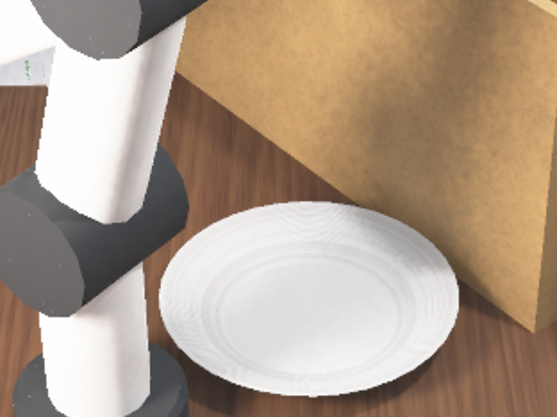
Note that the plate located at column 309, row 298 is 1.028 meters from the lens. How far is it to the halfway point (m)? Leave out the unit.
0.514

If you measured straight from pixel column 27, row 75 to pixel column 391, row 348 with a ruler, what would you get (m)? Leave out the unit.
0.327

